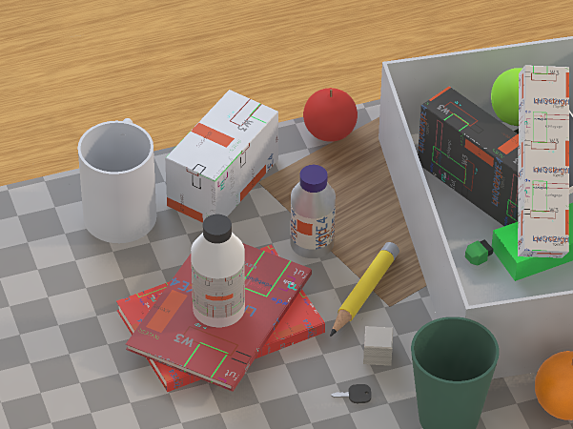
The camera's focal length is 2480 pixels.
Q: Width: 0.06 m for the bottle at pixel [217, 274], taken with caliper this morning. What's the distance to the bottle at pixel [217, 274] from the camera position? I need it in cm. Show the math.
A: Real size ≈ 6.0 cm (as stated)
Endpoints: (192, 270), (244, 270)
Size in pixels = 244 − 192 = 52 px
Depth = focal length × real size ÷ size in pixels = 2480 × 6.0 ÷ 52 = 286.2 cm
